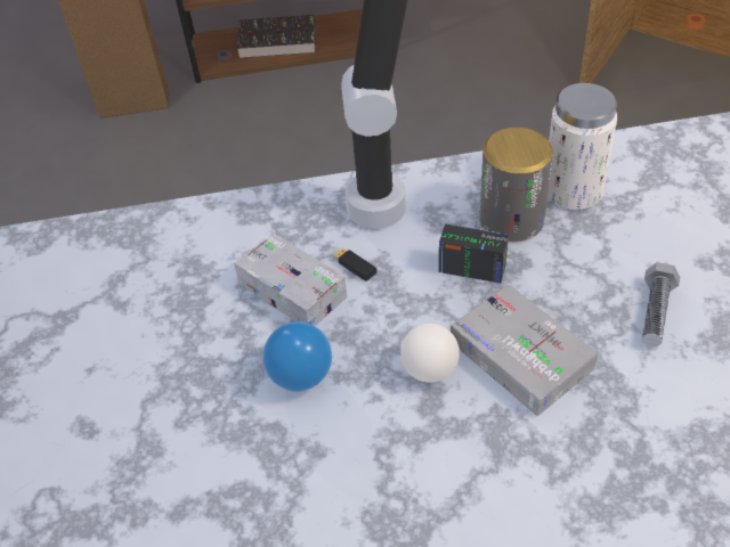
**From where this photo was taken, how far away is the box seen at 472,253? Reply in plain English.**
Somewhere near 92.3cm.

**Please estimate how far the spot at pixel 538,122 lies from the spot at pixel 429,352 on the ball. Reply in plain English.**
174.6cm or so.

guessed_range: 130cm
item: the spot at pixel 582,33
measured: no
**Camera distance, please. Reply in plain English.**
Estimated at 272.5cm.

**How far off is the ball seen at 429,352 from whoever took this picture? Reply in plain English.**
That's 82.6cm.

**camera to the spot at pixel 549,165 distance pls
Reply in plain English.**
It's about 91.8cm away.

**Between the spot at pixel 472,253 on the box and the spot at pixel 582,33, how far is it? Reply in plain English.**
Somewhere around 202.3cm.

